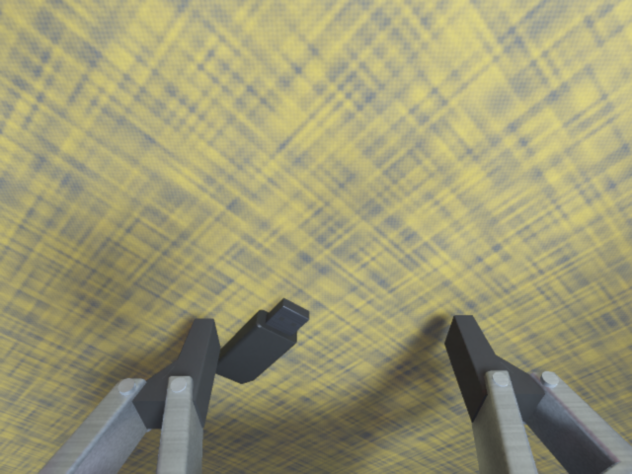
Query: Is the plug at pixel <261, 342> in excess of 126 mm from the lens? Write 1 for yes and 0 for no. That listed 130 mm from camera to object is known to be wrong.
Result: 1.
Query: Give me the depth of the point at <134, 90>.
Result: 102 mm.
